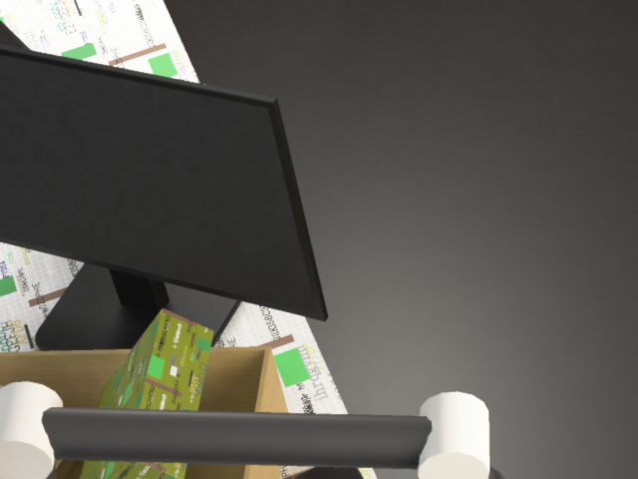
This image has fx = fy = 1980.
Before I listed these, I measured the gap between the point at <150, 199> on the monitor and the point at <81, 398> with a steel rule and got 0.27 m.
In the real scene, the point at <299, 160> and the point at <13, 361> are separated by 1.47 m, point to point.
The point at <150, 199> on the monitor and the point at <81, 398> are 0.27 m apart.
